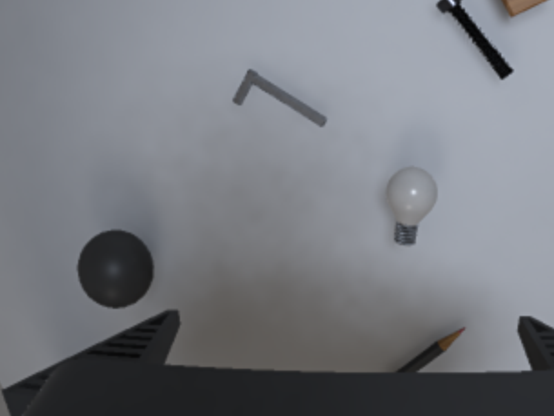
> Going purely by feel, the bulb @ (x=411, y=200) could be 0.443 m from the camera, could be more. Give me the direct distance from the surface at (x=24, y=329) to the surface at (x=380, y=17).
Roughly 0.421 m.
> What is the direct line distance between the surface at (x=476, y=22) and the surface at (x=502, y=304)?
Roughly 0.181 m.
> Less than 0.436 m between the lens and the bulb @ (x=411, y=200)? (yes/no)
Yes.
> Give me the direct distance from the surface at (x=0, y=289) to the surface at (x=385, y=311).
Roughly 0.359 m.
